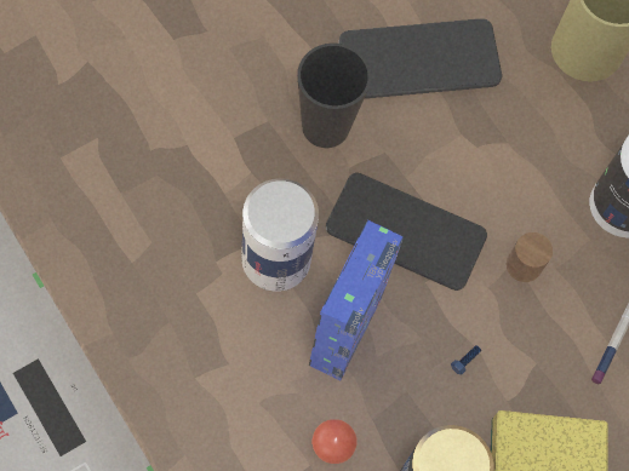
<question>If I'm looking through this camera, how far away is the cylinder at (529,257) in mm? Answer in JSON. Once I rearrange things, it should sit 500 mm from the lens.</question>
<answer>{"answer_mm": 1205}</answer>
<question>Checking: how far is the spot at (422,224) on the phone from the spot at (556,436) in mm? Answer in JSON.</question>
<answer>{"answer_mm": 237}</answer>
